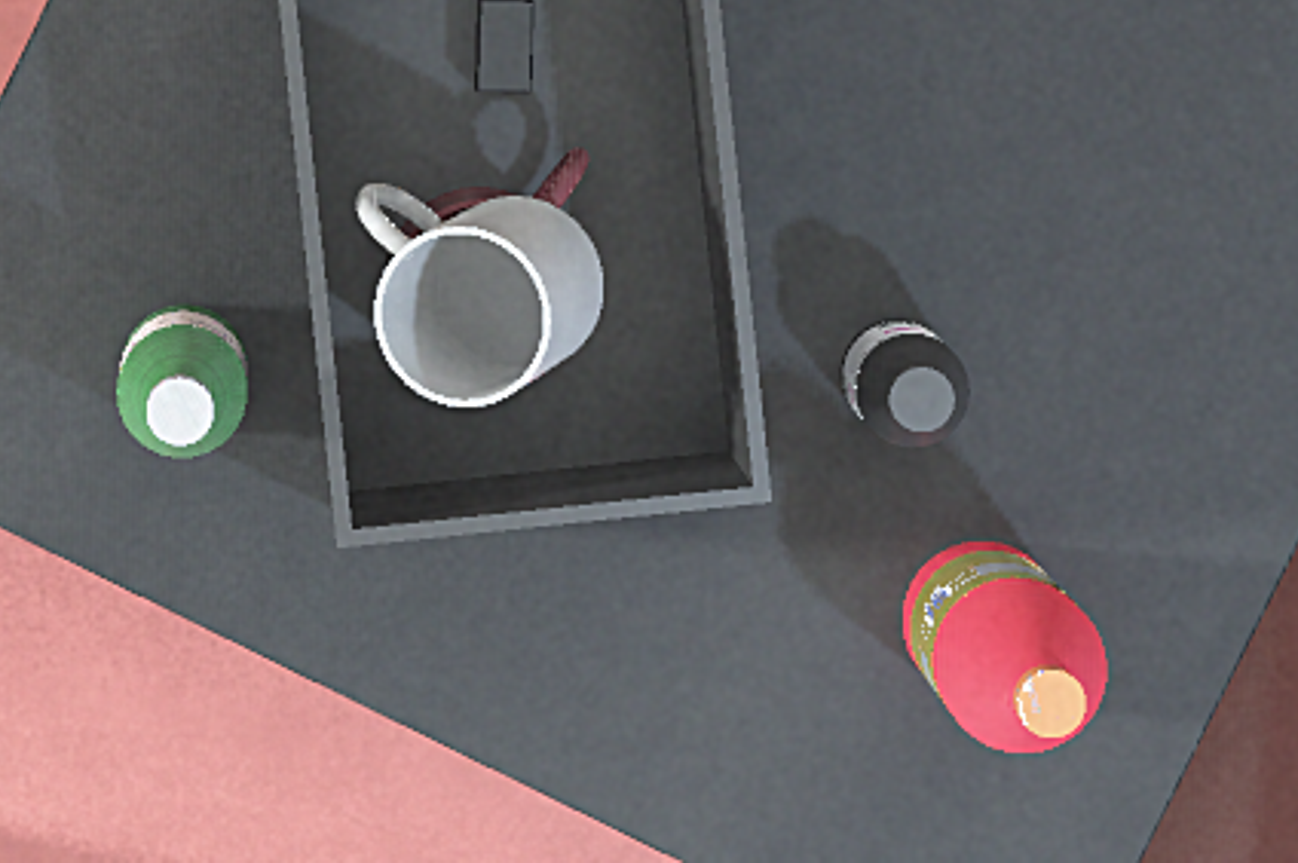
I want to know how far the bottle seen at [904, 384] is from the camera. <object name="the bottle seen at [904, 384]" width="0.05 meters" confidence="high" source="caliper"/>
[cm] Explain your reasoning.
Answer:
Real span ~ 5.0 cm (your figure)
Edge pixels: (866, 422), (944, 344)
Apparent span = sqrt((944 - 866)**2 + (422 - 344)**2) = 110 px
Focal length ~ 7120 px
Distance from the camera = focal length * real span / apparent span = 7120 * 5.0 / 110 = 323.6 cm
